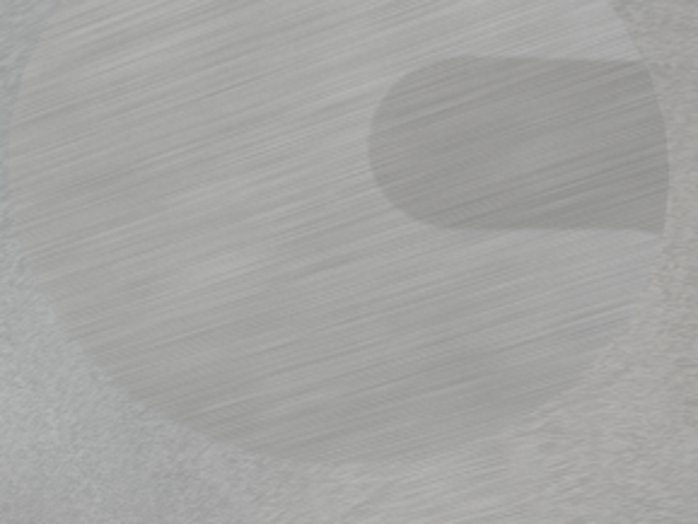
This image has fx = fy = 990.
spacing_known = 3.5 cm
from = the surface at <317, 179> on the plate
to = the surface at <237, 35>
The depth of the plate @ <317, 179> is 22.3 cm.
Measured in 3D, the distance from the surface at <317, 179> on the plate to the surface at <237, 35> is 3.5 cm.
